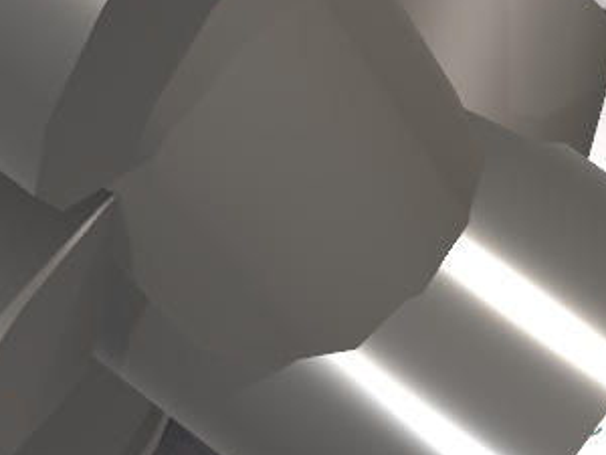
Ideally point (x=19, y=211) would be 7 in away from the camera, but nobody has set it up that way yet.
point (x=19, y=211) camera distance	13 in
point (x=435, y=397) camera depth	15 in
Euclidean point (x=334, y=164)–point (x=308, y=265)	1 in
